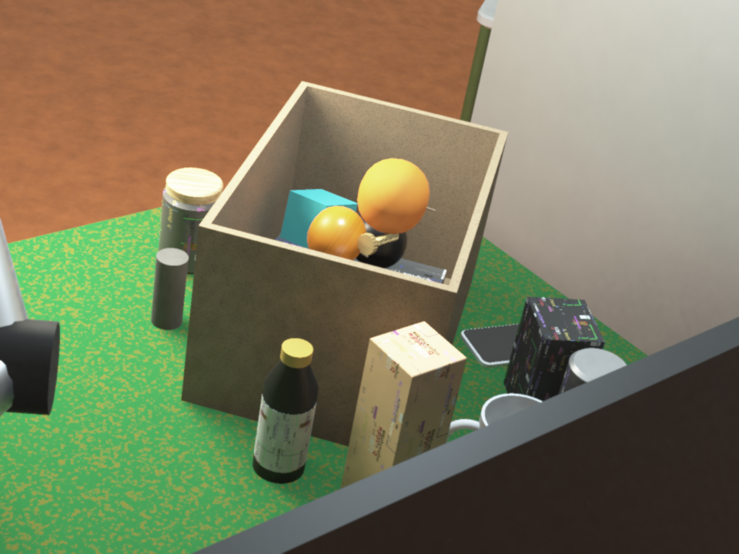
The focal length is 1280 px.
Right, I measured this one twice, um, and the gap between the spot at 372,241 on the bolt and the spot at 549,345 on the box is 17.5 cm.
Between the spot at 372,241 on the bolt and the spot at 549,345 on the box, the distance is 17.5 cm.
